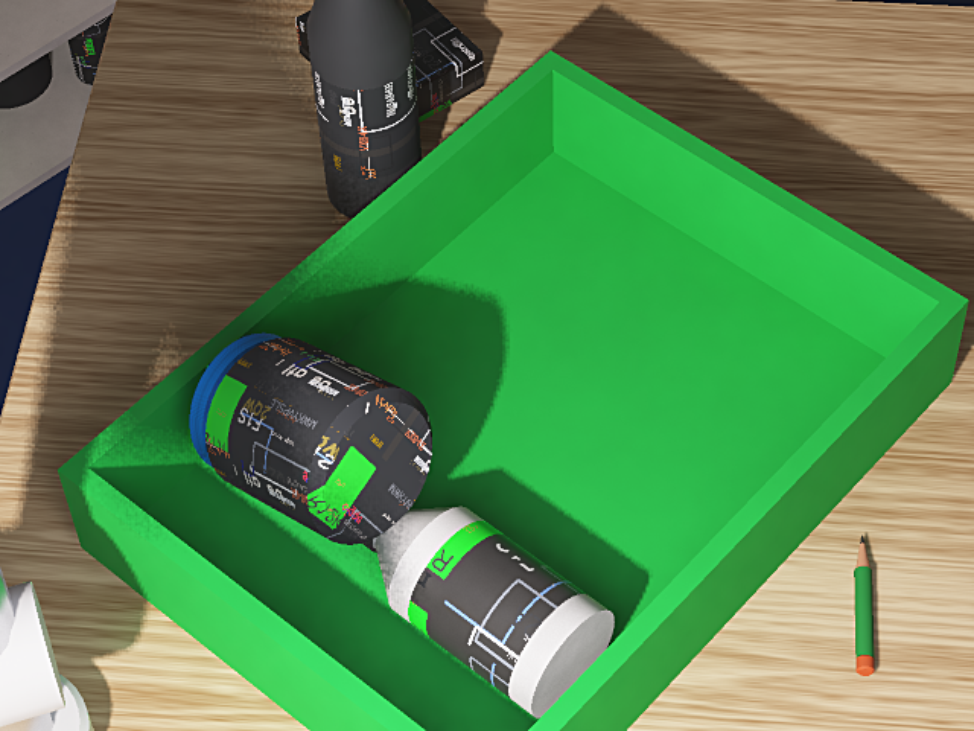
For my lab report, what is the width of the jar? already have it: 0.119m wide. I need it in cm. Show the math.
Physical size ~ 11.9 cm (your figure)
No estimate is needed, so the answer is 11.9 cm.
